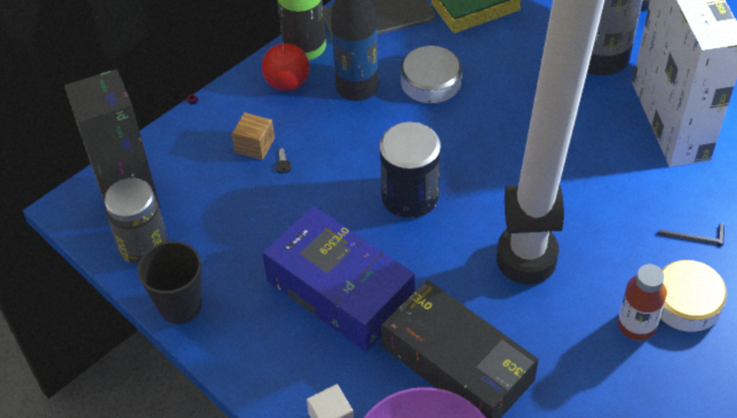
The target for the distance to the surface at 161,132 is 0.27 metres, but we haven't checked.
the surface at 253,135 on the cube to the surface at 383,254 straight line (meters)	0.27
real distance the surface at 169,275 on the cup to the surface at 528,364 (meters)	0.44
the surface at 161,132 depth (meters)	1.6
